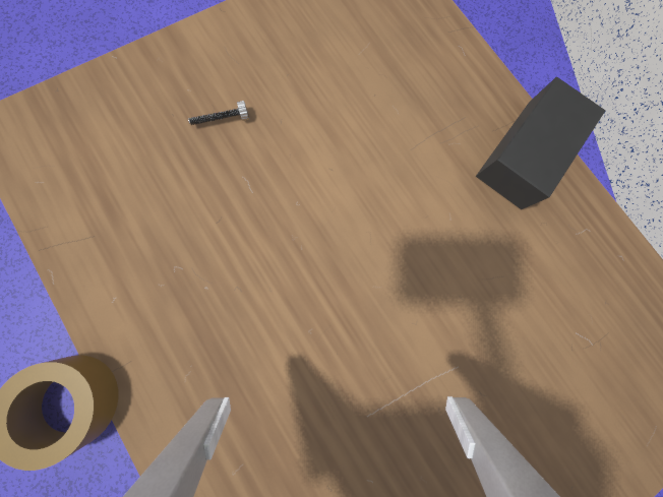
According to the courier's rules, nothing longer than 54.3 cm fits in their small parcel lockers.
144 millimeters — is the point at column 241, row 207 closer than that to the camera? No.
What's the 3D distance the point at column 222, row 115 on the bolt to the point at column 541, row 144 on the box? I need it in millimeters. 210
